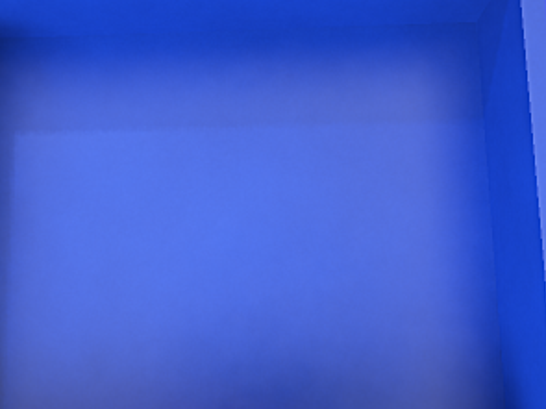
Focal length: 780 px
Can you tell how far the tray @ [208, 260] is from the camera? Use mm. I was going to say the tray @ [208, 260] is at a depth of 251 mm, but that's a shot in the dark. 240 mm
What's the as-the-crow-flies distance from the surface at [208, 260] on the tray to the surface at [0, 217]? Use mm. 68 mm
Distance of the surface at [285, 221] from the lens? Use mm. 242 mm
